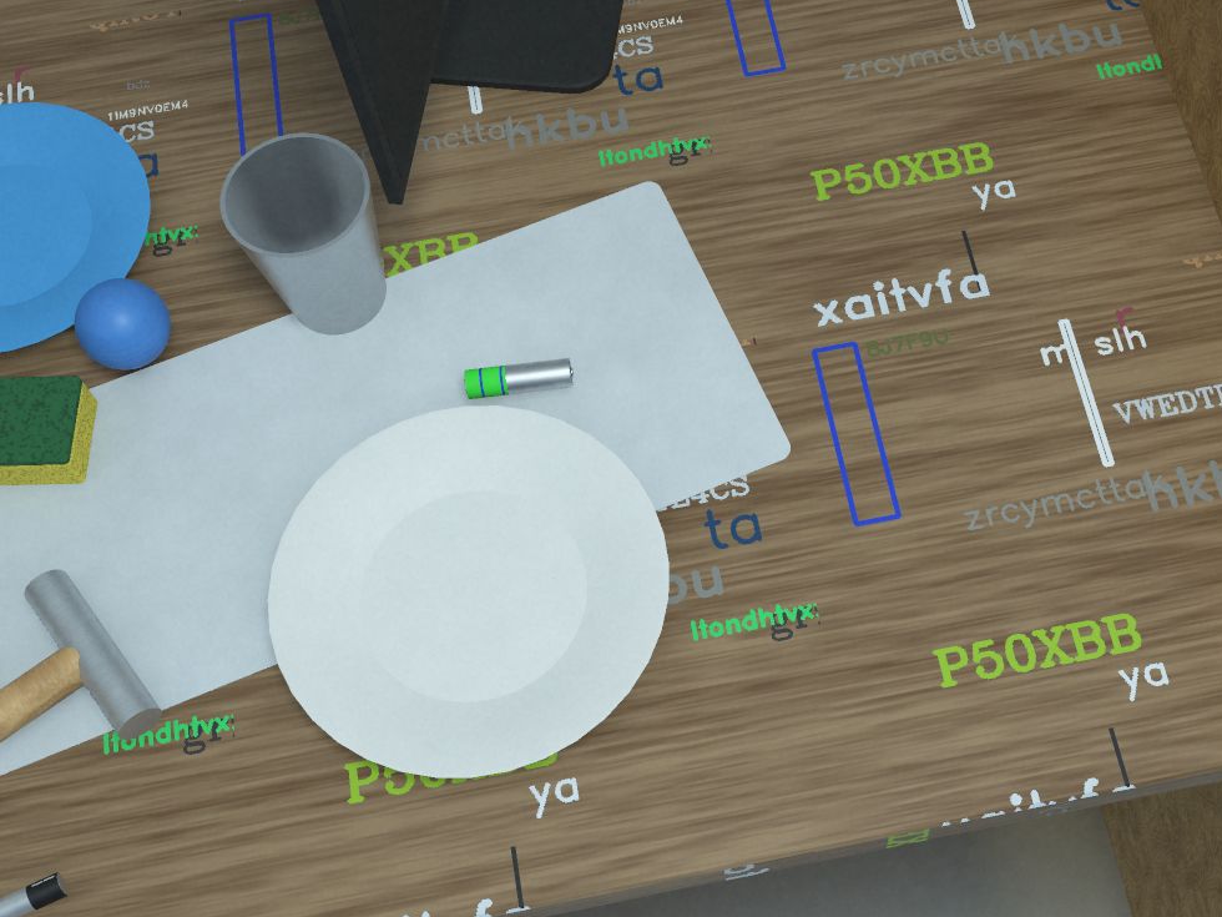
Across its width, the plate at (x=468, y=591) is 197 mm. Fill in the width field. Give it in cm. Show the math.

True size ≈ 19.7 cm (from the question)
No estimate is needed, so the answer is 19.7 cm.
